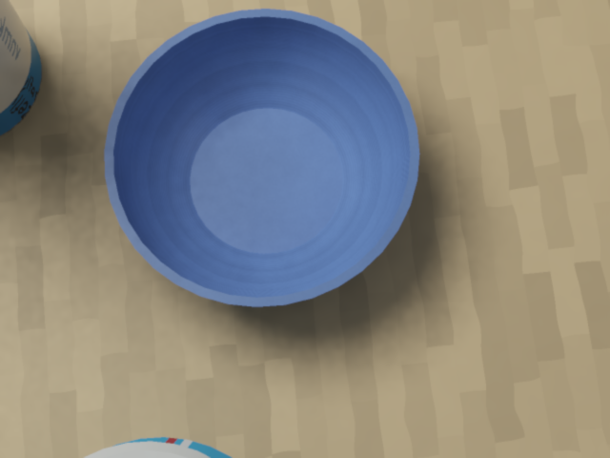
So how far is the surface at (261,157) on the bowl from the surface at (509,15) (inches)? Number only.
4.2
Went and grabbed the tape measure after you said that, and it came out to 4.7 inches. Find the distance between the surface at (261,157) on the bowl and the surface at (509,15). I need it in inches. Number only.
4.7
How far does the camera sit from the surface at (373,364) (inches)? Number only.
16.3
